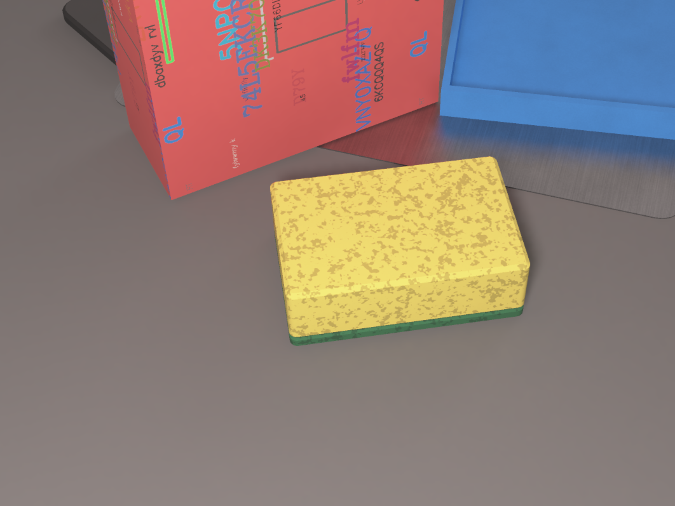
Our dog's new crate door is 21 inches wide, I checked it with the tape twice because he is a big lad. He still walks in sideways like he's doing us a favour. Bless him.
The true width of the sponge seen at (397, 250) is 3.1 inches.
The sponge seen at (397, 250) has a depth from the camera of 21 inches.
